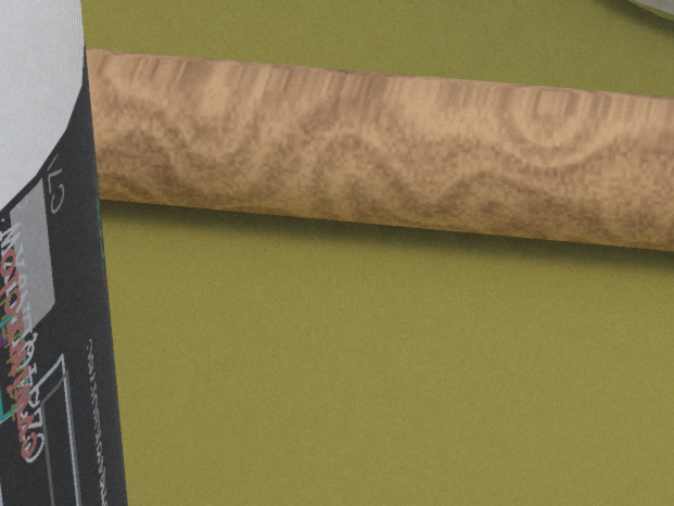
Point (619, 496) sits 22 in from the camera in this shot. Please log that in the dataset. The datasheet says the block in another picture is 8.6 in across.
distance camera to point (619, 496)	22 in
